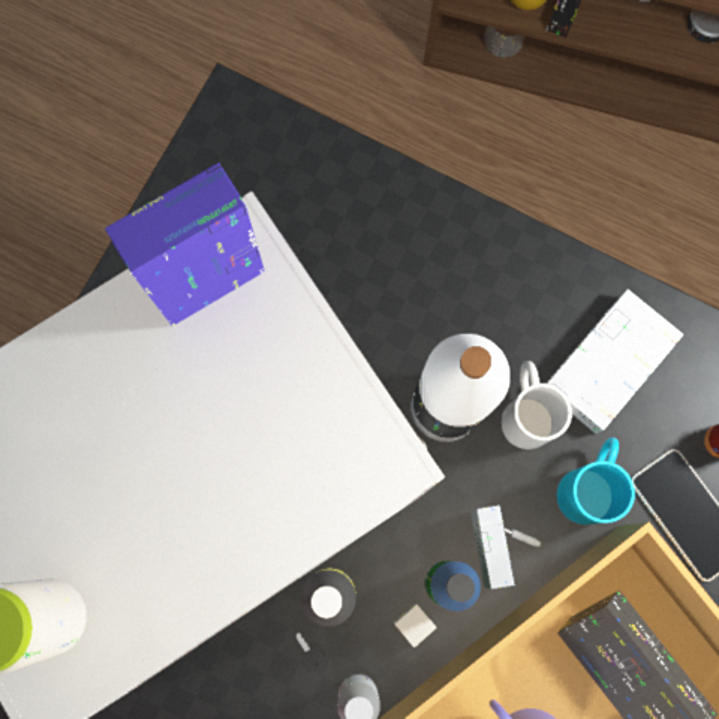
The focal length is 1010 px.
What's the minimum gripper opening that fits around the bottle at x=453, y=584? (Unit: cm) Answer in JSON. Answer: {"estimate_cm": 5.3}
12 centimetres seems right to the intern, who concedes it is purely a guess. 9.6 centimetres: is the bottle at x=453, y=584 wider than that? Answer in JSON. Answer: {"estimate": false}
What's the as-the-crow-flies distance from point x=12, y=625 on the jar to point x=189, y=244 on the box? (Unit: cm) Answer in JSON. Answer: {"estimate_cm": 28}
